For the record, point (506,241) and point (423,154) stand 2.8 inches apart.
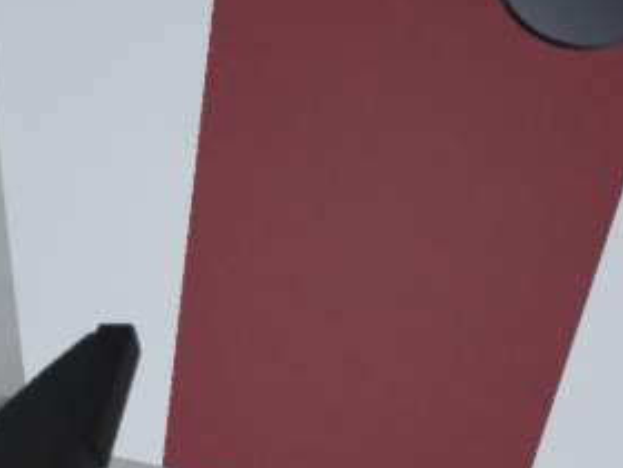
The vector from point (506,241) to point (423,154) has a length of 2.8 inches.
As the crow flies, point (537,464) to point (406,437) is 3.4 inches.
